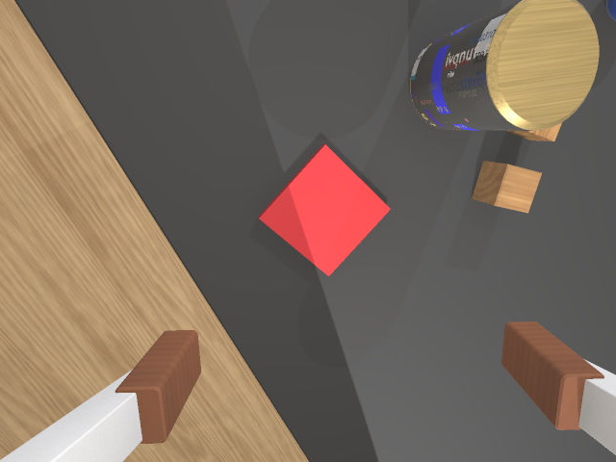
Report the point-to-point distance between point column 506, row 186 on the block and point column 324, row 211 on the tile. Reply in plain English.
The distance from point column 506, row 186 on the block to point column 324, row 211 on the tile is 15.3 cm.
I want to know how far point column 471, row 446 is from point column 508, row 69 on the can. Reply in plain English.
The vector from point column 508, row 69 on the can to point column 471, row 446 has a length of 40.7 cm.
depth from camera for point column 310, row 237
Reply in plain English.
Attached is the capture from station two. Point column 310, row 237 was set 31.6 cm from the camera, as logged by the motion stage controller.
In camera coordinates, point column 310, row 237 has a depth of 31.6 cm.
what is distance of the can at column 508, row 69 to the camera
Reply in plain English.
Measured from the camera, the can at column 508, row 69 is 20.4 cm away.
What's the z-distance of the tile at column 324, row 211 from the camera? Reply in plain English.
In camera coordinates, the tile at column 324, row 211 has a depth of 31.2 cm.
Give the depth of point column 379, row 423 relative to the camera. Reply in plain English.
The camera sees point column 379, row 423 at a depth of 39 cm.
